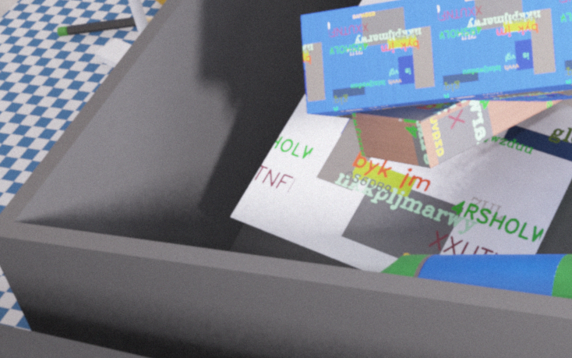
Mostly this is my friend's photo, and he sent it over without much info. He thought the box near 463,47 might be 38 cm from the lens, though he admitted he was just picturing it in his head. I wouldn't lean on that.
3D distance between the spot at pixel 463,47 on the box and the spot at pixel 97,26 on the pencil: 64.4 cm
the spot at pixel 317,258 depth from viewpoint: 87.8 cm
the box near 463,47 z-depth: 63.2 cm
